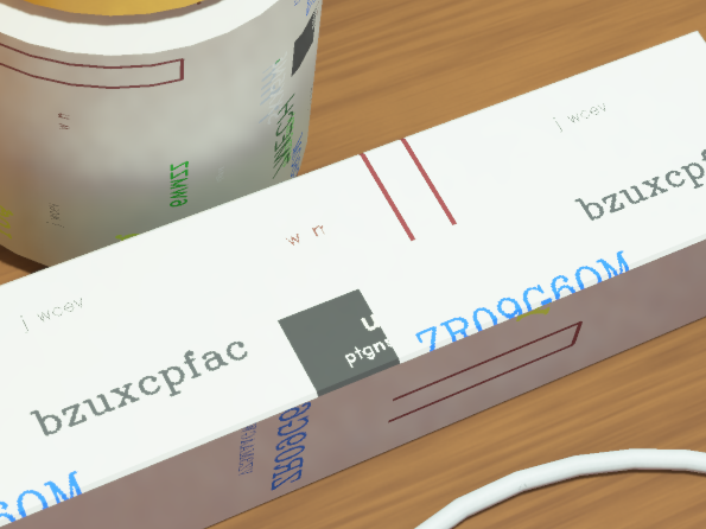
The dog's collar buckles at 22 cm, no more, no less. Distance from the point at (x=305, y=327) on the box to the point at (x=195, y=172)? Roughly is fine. ~4 cm.
